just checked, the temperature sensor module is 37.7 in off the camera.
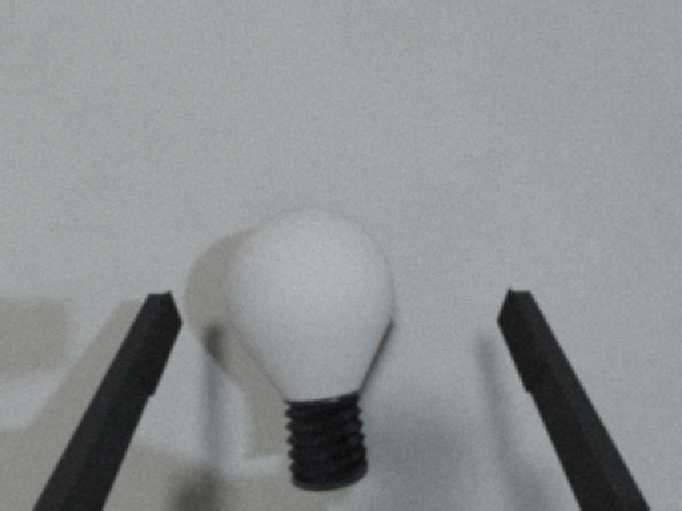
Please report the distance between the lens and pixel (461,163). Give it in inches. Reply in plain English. The camera sees pixel (461,163) at a depth of 7.4 in.
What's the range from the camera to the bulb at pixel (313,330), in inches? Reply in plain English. The bulb at pixel (313,330) has a depth from the camera of 4.2 in.
